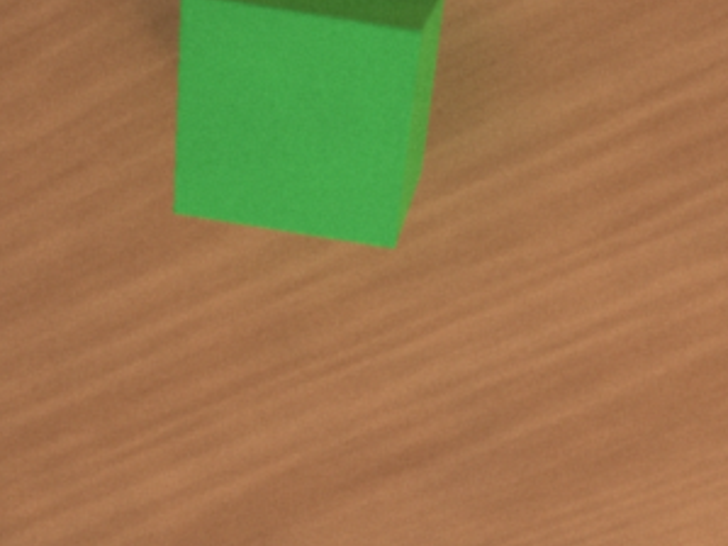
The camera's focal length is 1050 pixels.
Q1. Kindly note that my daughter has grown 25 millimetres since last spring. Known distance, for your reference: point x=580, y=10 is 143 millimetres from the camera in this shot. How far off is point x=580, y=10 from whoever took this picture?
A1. From what you told me, 143 millimetres.

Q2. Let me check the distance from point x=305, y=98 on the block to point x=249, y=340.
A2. It comes to 60 millimetres.

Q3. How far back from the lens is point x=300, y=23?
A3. The depth is 122 millimetres.

